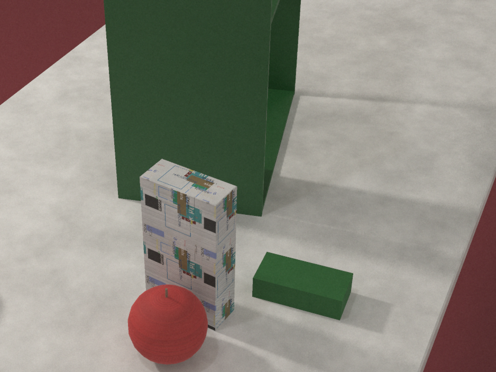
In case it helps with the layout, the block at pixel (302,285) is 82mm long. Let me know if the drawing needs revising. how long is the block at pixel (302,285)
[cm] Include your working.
True size = 8.2 cm (given)
Answer: 8.2 cm
